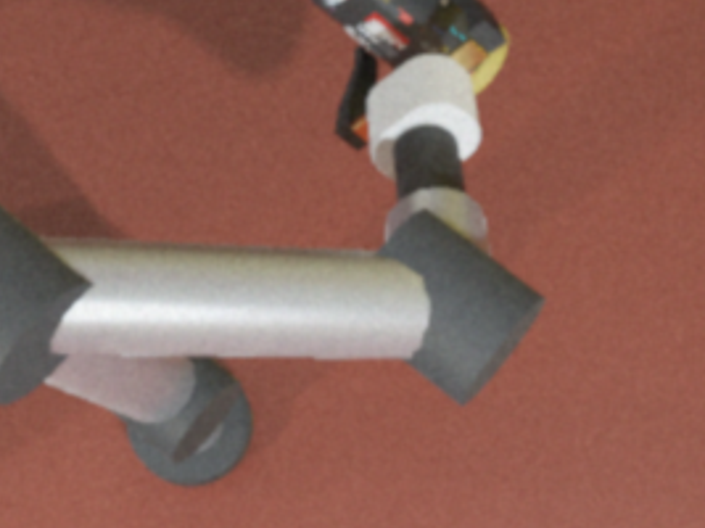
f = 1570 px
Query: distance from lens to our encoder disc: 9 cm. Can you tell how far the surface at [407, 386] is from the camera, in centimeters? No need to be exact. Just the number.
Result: 139
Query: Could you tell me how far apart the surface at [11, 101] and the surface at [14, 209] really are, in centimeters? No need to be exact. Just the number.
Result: 11
